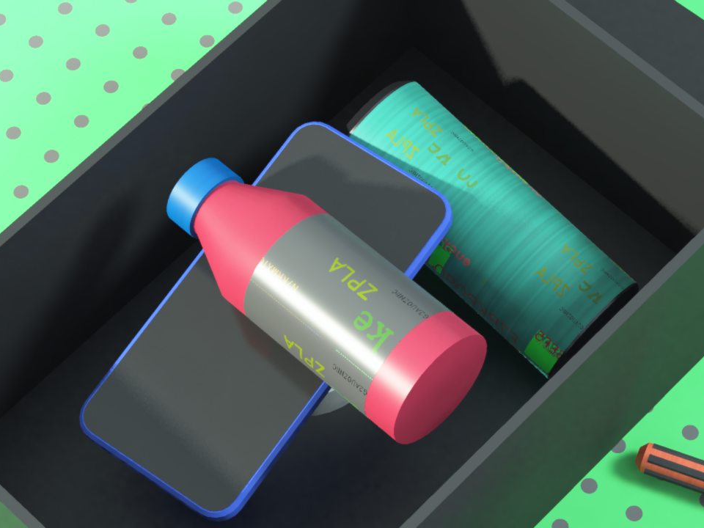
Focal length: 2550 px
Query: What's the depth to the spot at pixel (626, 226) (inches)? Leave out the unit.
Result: 43.3
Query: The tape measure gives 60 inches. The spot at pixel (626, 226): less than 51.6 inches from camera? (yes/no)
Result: No
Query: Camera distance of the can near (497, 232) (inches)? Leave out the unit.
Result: 55.8
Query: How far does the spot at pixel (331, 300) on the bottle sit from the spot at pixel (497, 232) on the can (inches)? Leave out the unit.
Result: 5.6
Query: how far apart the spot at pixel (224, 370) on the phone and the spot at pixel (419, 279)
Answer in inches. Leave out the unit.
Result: 6.8
